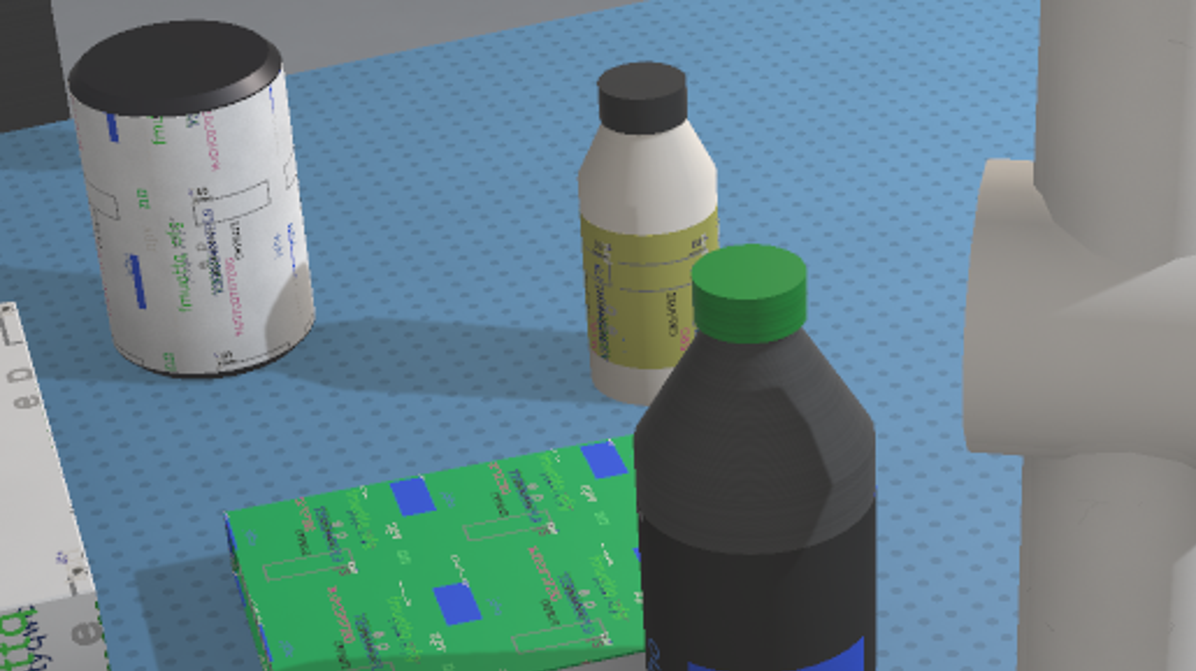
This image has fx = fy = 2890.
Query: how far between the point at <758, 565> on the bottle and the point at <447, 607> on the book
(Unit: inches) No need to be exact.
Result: 6 inches
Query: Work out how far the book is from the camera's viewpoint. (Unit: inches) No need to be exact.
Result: 34 inches
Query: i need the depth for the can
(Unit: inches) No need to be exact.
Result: 39 inches
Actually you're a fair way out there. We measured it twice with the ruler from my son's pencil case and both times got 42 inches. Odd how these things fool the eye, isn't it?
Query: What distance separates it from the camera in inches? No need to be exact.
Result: 42 inches
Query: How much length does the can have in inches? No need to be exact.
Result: 5 inches
